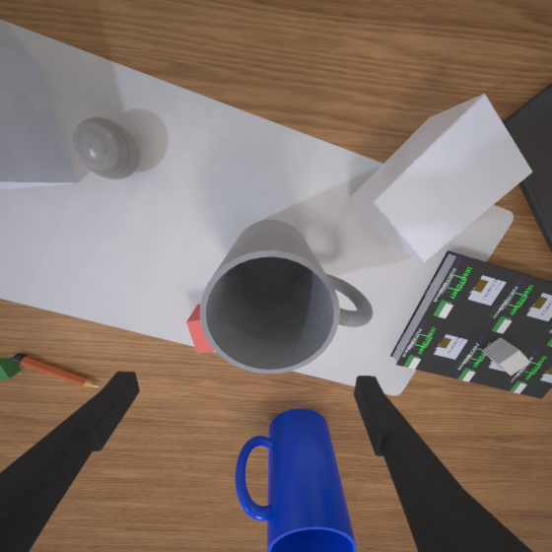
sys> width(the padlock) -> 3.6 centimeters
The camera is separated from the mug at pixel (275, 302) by 21.1 centimeters.
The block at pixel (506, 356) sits 22.6 centimeters from the camera.
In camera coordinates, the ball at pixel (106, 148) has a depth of 15.7 centimeters.
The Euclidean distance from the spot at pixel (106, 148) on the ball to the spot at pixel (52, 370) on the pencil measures 24.4 centimeters.
